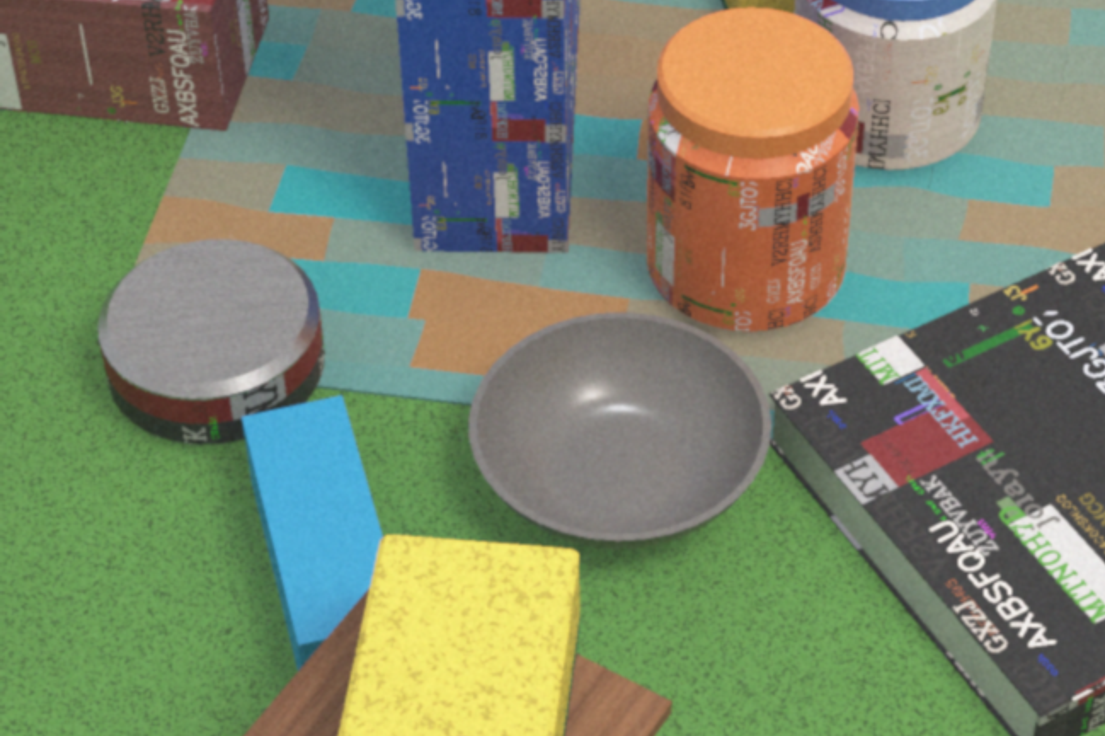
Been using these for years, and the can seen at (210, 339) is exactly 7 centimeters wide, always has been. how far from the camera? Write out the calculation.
Actual size ~ 7.0 cm (given)
Edges: (102, 360), (320, 324)
Size in pixels = sqrt((320 - 102)**2 + (360 - 324)**2) = 221 px
Focal length ~ 2600 px
Distance from the camera = focal length * actual size / size in pixels = 2600 * 7.0 / 221 = 82.4 cm
